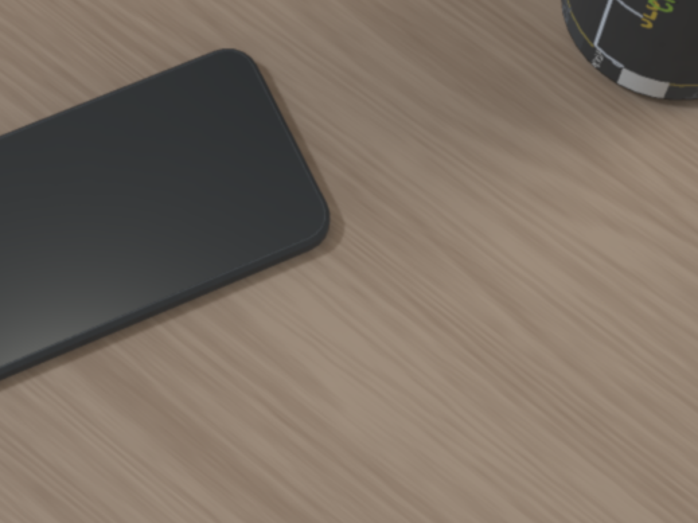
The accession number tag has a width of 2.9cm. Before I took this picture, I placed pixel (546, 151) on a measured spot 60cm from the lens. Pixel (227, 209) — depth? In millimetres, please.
That's 579 millimetres.

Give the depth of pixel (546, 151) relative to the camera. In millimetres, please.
It's 600 millimetres, as stated.

